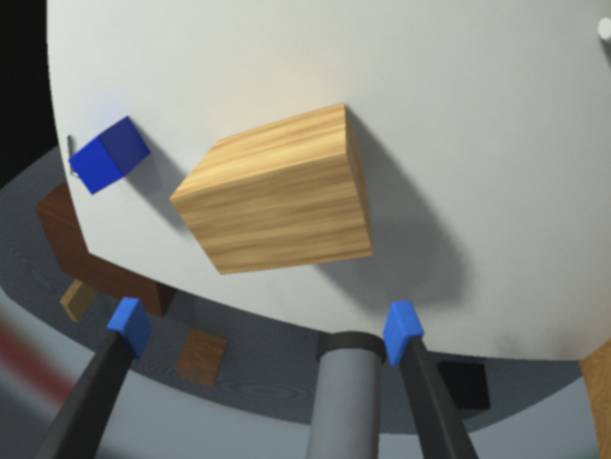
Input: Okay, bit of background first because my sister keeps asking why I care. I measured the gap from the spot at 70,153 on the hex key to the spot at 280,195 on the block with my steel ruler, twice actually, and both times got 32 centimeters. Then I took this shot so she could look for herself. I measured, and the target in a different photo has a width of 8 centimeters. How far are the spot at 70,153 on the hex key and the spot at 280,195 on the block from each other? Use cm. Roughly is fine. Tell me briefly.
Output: 32 centimeters
